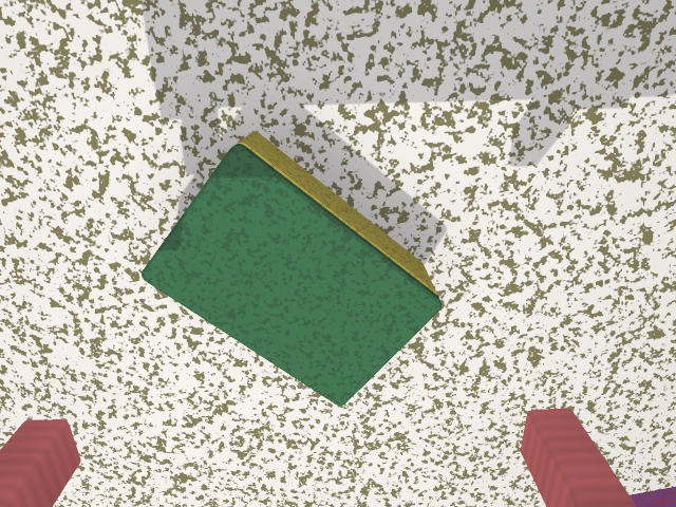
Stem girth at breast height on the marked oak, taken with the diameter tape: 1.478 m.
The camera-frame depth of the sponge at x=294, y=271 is 0.155 m.
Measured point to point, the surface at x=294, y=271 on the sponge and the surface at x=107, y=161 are 0.09 m apart.
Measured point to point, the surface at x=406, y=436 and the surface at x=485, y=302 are 0.083 m apart.
